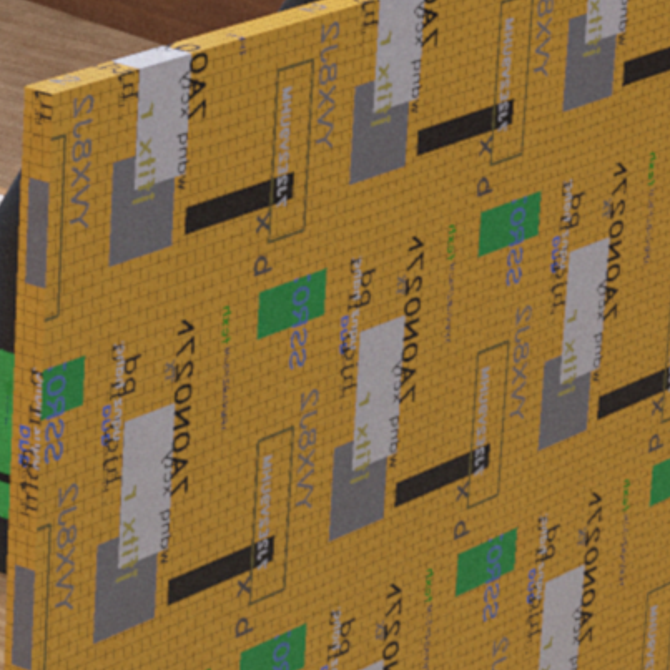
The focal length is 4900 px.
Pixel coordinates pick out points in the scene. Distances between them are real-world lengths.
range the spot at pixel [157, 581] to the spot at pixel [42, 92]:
0.34 metres
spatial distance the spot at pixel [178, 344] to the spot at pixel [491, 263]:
0.32 metres
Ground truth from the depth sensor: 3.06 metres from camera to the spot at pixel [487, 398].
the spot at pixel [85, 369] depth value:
2.71 metres
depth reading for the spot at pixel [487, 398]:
3.06 metres
